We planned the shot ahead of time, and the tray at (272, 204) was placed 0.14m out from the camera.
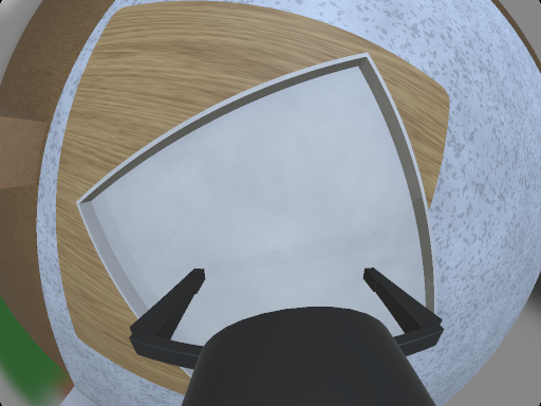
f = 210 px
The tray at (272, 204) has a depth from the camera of 0.14m.
